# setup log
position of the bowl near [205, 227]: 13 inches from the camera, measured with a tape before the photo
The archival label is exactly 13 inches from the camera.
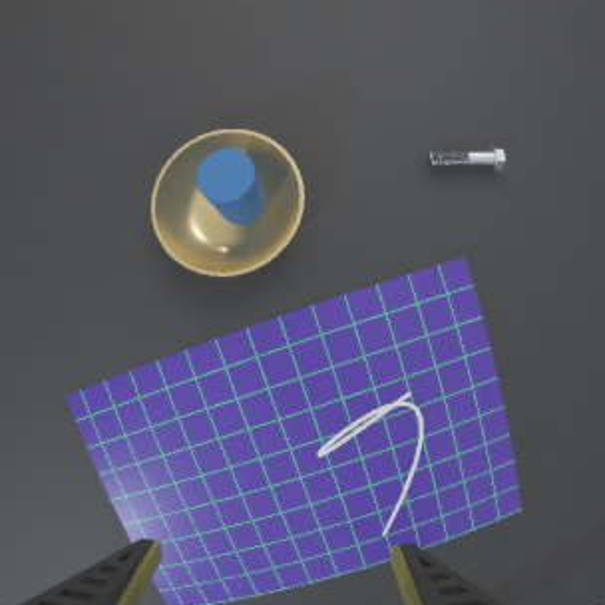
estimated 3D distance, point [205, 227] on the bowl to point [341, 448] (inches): 8
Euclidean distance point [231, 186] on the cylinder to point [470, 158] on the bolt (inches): 8
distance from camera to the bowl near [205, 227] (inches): 13
